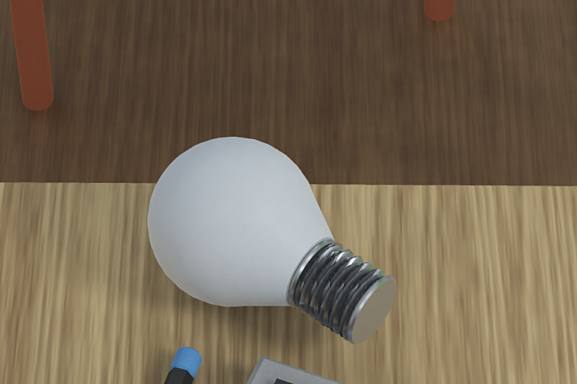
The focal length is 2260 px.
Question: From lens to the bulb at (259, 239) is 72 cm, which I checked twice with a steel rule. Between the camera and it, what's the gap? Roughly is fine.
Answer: 72 cm

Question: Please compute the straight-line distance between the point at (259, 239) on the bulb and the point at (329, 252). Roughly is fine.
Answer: around 2 cm

